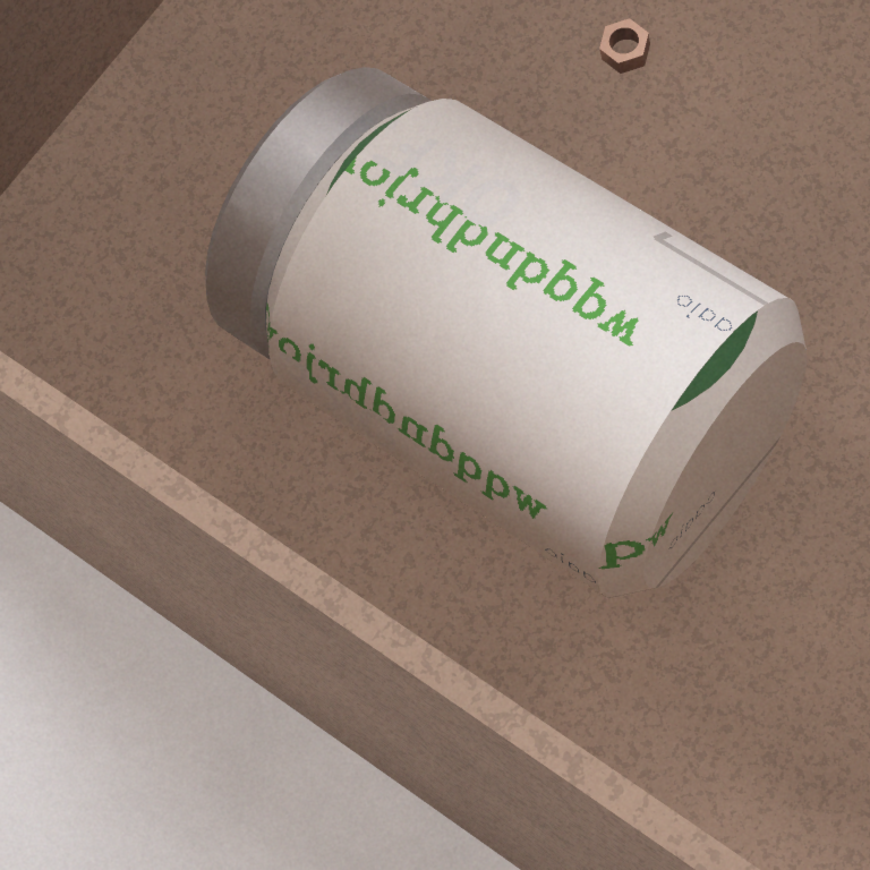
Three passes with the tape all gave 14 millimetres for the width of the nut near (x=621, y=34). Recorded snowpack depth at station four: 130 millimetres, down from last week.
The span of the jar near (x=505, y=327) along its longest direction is 147 millimetres.
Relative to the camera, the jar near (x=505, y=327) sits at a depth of 550 millimetres.
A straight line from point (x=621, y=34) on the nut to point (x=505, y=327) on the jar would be 146 millimetres long.
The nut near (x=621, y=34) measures 14 millimetres across.
